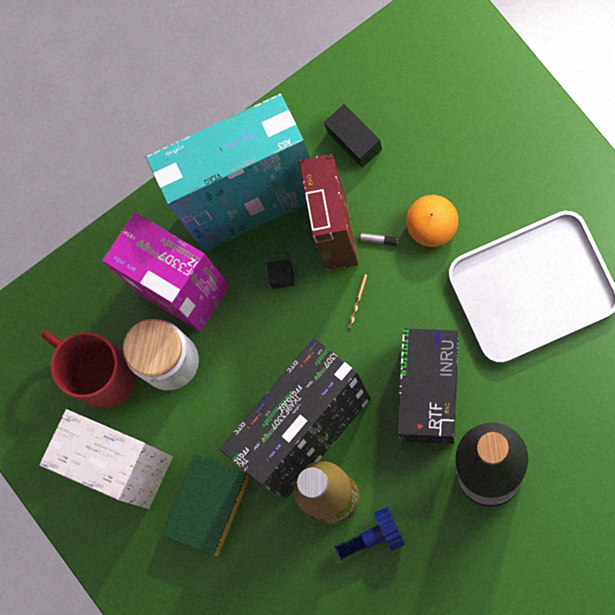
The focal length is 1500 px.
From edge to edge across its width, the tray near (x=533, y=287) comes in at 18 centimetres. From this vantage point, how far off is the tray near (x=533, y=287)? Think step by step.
Physical size = 18.0 cm (given)
Edges: (466, 317), (600, 257)
Apparent size = √((600 − 466)² + (317 − 257)²) = 147 px
Distance = focal length × physical size ÷ apparent size = 1500 × 18.0 ÷ 147 = 183.7 cm
